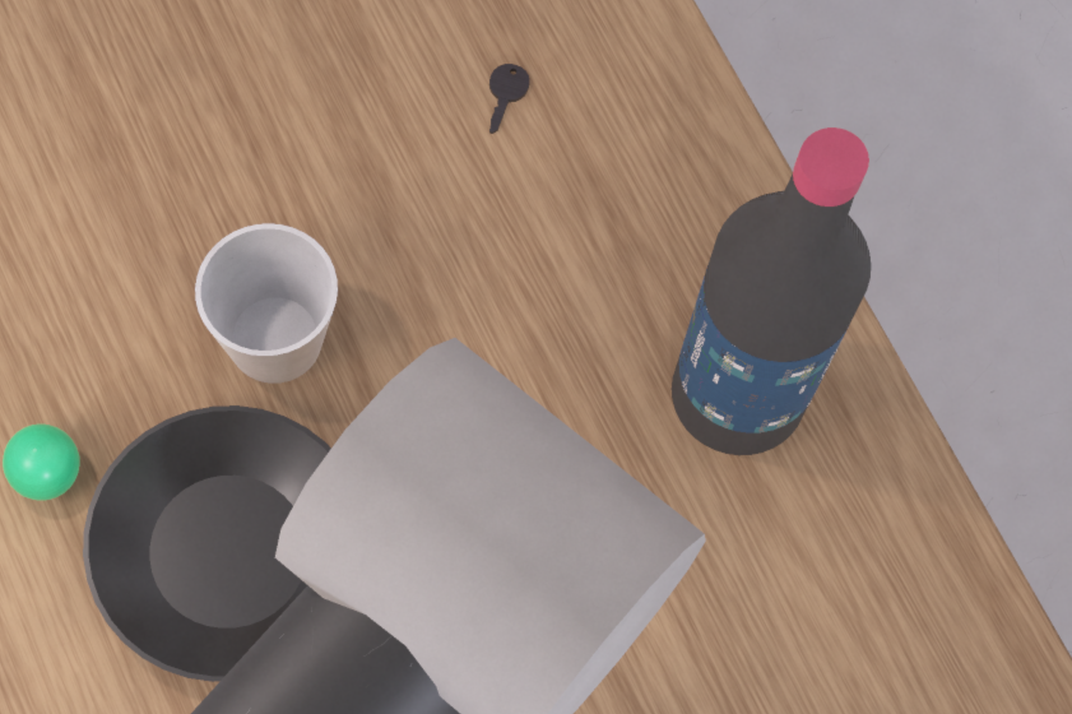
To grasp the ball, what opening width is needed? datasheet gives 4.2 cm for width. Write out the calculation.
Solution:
Physical size ≈ 4.2 cm (from the question)
No estimate is needed, so the answer is 4.2 cm.
